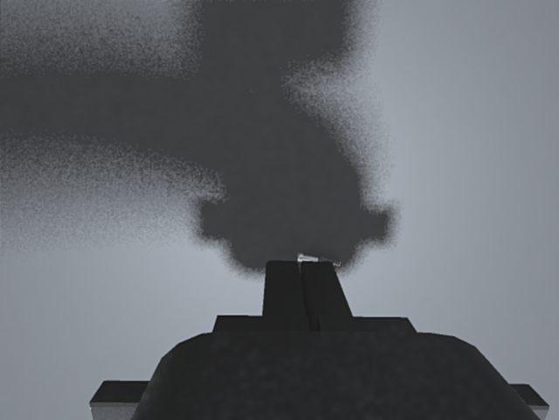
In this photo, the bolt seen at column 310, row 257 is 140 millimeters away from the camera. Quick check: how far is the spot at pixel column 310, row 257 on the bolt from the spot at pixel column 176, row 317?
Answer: 81 millimeters
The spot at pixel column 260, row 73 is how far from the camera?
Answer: That's 117 millimeters.
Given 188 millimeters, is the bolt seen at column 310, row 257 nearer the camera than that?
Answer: yes
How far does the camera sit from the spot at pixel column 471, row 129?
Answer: That's 125 millimeters.
